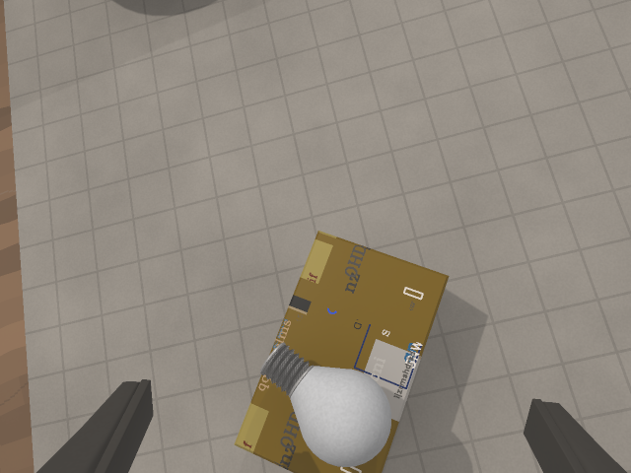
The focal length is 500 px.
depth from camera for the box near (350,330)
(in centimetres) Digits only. 16.4
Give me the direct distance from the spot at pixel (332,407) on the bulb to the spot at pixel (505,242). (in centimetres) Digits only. 9.7
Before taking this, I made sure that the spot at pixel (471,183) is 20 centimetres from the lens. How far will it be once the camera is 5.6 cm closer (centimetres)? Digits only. 14.4
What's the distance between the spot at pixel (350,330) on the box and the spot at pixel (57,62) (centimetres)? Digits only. 19.4
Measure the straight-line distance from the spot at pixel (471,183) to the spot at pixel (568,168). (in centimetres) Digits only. 3.7
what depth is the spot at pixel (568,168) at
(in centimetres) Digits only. 19.6
